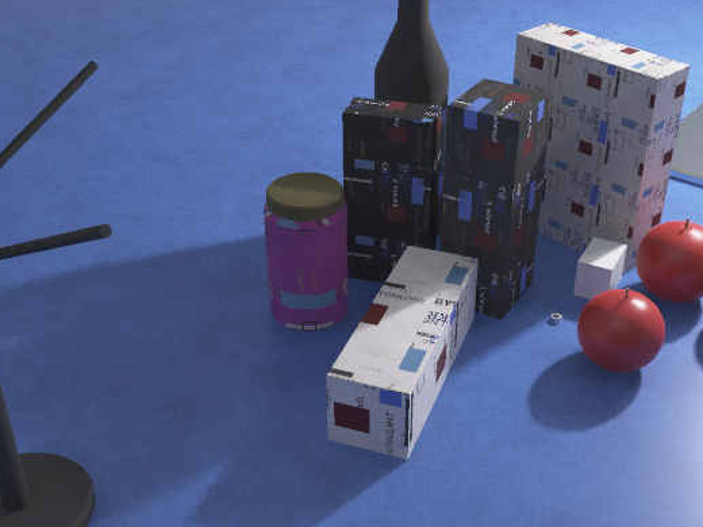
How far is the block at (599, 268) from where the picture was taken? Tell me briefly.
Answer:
The distance from the camera to the block at (599, 268) is 963 millimetres.
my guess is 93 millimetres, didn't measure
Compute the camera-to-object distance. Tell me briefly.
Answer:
The distance between the lens and the block at (599, 268) is 963 millimetres.
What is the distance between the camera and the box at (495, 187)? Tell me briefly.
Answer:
The z-distance from the camera to the box at (495, 187) is 888 millimetres.
